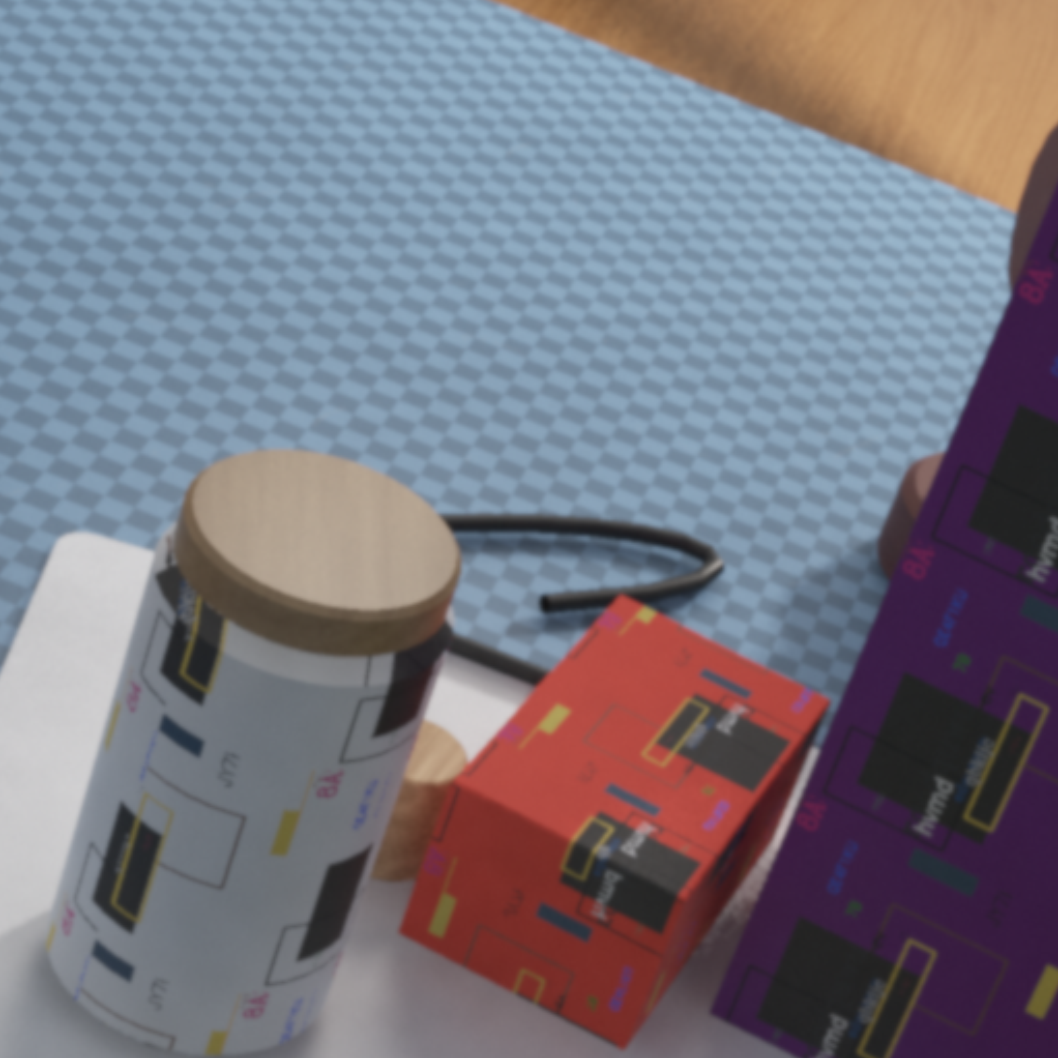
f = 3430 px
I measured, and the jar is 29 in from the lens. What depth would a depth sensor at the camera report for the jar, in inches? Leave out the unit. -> 29
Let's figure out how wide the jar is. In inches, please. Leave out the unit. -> 2.6
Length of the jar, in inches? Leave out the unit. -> 5.5
